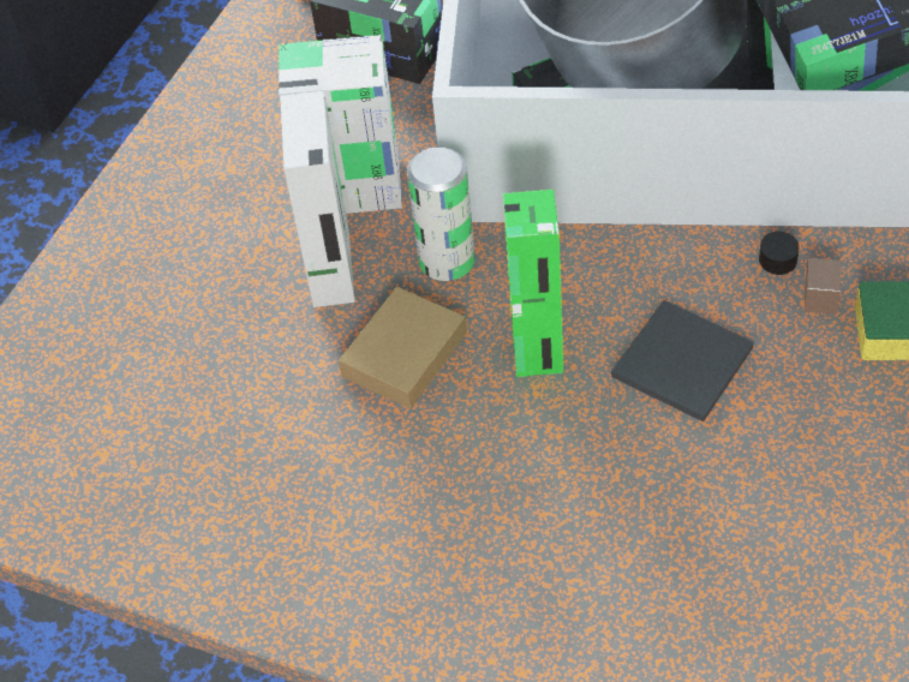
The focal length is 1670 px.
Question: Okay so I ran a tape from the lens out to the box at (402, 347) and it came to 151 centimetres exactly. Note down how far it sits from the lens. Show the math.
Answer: Depth ≈ 151.0 cm, as given
Answer: 151.0 cm
